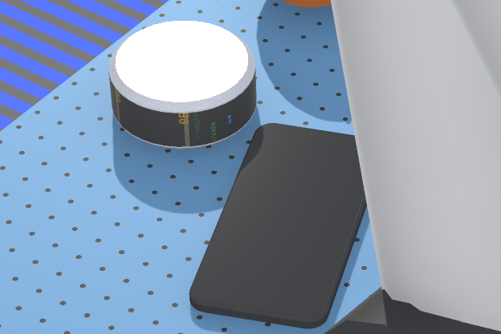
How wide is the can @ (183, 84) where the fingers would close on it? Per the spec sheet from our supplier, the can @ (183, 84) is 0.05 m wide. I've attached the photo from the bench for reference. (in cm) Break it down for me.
Real span ~ 5.0 cm (given)
Answer: 5.0 cm
